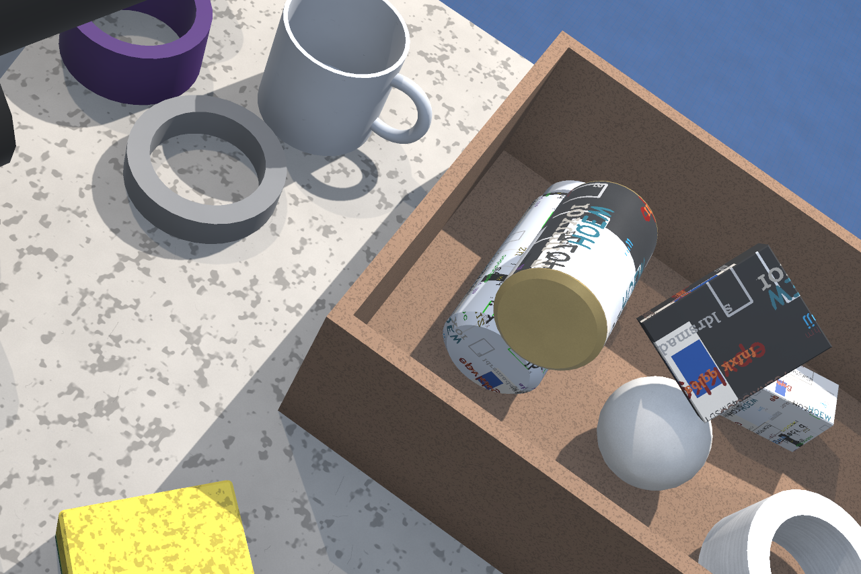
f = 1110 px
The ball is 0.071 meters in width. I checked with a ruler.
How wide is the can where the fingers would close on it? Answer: 0.063 meters
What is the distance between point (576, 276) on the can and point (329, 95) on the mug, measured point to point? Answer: Straight line: 0.236 meters.
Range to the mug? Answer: The depth is 0.734 meters.
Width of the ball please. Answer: Based on your figure, 0.071 meters.
